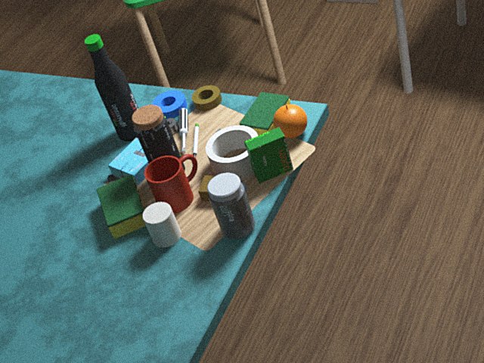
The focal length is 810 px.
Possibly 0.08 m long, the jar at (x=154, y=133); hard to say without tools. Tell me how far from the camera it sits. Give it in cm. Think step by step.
Physical span: about 9.5 cm
Edges: (143, 107), (162, 156)
Span in the image = sqrt((162 - 143)^2 + (156 - 107)^2) = 53 px
Distance from the camera = focal length * physical span / span in the image = 810 * 9.5 / 53 = 145.2 cm
